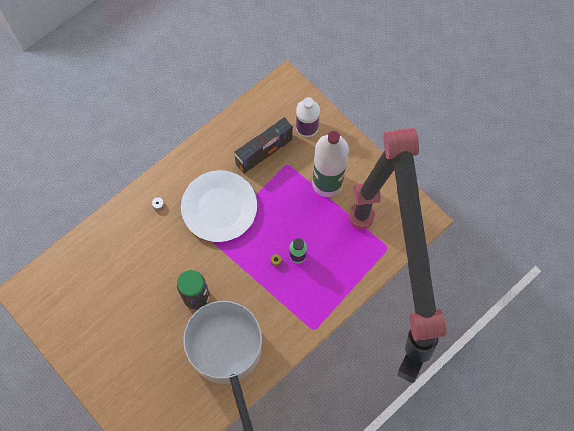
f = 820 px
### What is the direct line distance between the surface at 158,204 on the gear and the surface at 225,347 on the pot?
0.45 m.

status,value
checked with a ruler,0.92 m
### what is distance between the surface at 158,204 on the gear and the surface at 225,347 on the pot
0.92 m.

